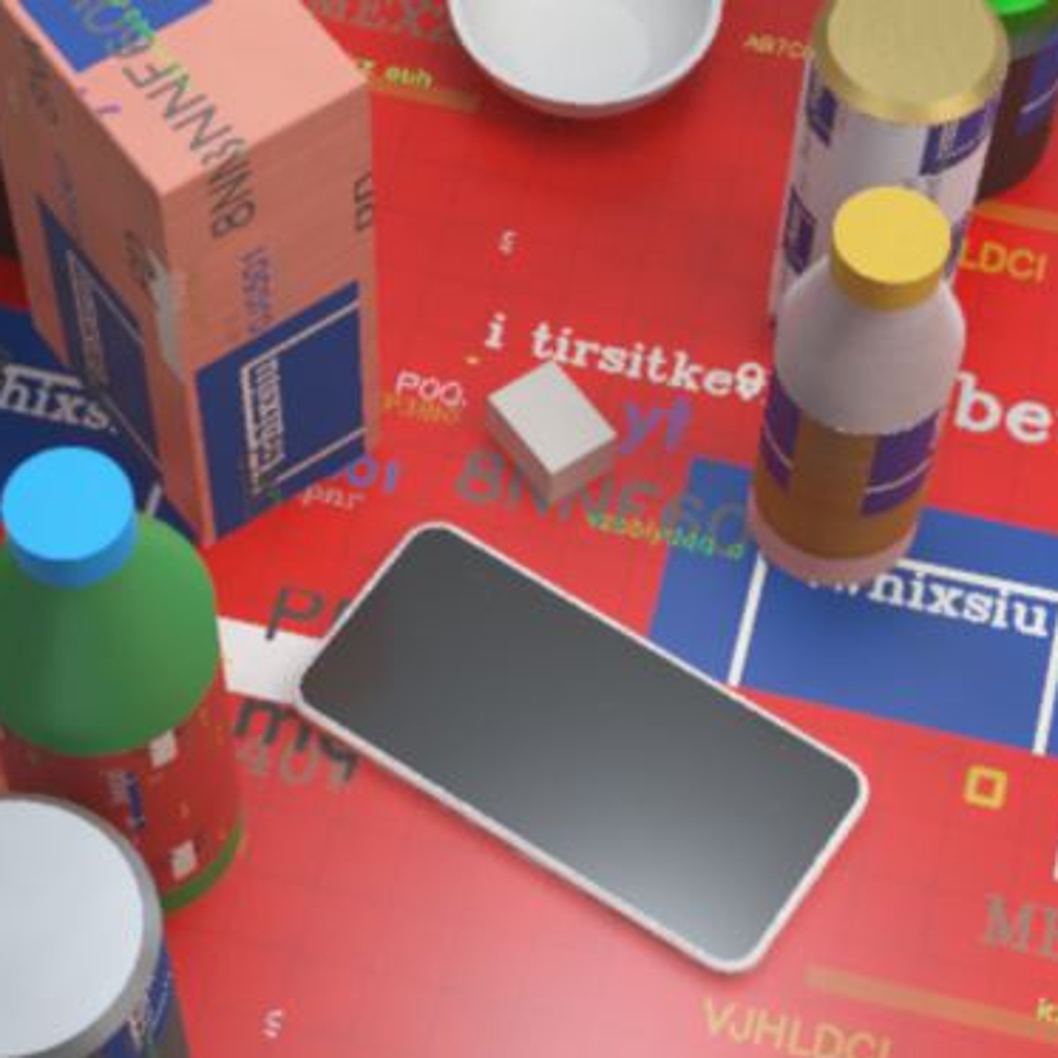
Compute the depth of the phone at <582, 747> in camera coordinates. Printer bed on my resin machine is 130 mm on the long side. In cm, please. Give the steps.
True size ≈ 15.4 cm
Edge pixels: (353, 603), (808, 886)
Apparent size = sqrt((808 - 353)^2 + (886 - 603)^2) = 536 px
Focal length ≈ 3090 px
Depth = focal length * true size / apparent size = 3090 * 15.4 / 536 = 88.8 cm
